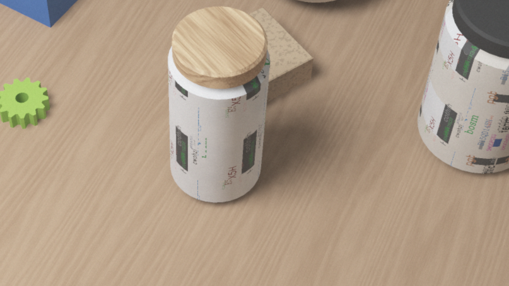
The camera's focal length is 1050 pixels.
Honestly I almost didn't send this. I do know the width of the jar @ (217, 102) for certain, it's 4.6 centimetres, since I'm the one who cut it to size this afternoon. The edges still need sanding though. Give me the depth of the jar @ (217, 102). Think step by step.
Actual size: about 4.6 cm (from the question)
Edge pixels: (169, 104), (266, 104)
Size in the image = 266 - 169 = 97 px
Depth = focal length * actual size / size in the image = 1050 * 4.6 / 97 = 49.8 cm
